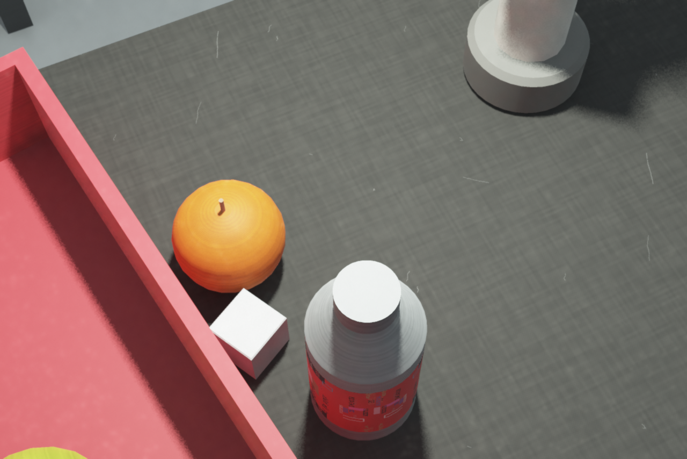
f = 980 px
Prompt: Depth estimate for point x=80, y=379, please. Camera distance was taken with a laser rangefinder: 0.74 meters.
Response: 0.74 meters.

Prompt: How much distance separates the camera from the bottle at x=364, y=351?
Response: 0.604 meters.

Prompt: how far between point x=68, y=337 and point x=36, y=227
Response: 0.104 meters.

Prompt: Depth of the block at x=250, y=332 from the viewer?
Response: 0.718 meters.

